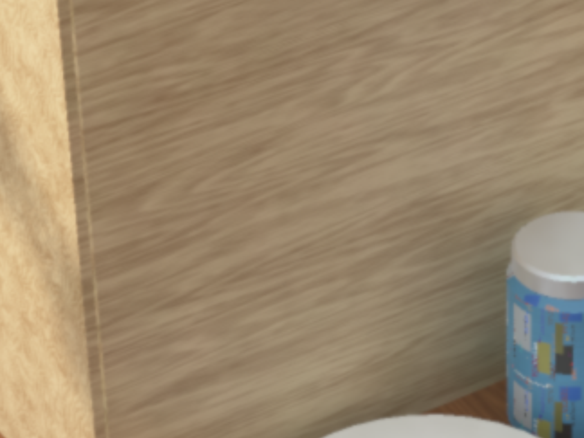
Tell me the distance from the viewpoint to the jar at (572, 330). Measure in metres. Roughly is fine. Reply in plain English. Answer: The depth of the jar at (572, 330) is 1.9 meters.
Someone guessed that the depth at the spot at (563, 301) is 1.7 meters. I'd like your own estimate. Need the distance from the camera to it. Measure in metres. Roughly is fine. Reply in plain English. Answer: Measured from the camera, the spot at (563, 301) is 1.9 meters away.
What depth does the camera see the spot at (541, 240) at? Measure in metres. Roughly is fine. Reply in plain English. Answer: The camera is separated from the spot at (541, 240) by 1.9 meters.
